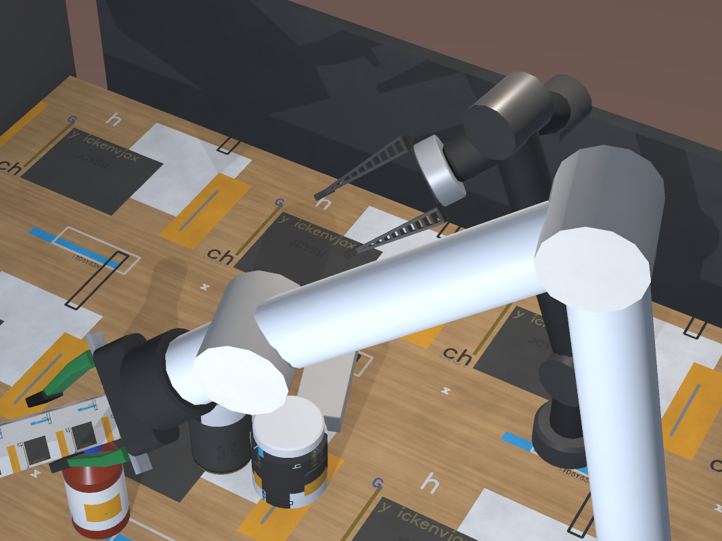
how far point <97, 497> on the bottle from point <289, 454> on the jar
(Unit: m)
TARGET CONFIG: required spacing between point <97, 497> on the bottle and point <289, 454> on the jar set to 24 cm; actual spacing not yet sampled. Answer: 0.194
